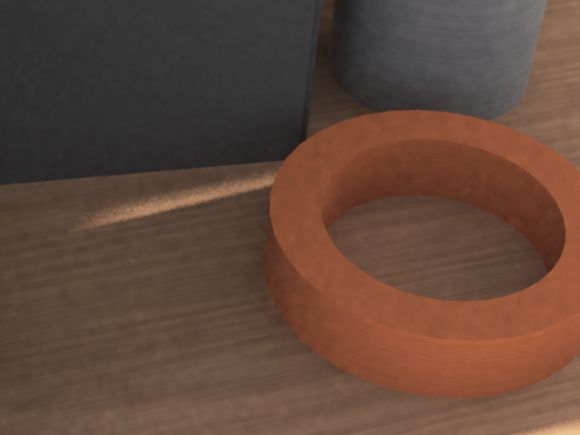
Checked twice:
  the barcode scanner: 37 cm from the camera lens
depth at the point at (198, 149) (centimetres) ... 49
